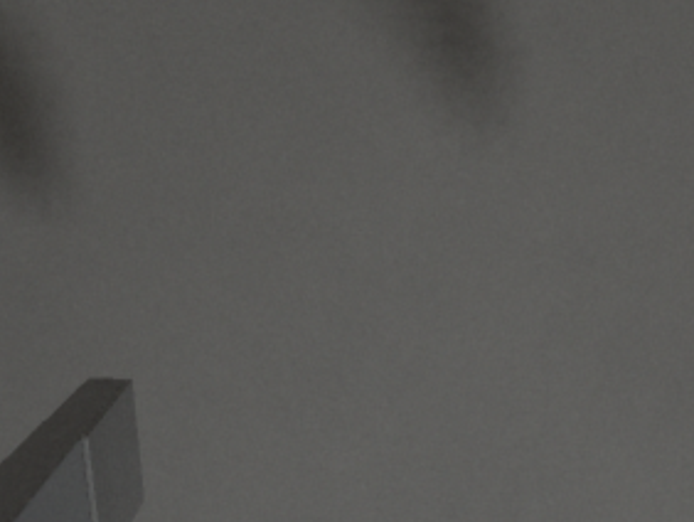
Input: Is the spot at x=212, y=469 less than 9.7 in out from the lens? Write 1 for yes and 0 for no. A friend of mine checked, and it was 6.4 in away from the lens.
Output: 1
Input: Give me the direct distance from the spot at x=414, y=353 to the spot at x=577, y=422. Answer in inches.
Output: 1.5
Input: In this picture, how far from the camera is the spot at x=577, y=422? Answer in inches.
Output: 6.6
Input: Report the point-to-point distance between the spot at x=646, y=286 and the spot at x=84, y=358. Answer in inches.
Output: 4.4
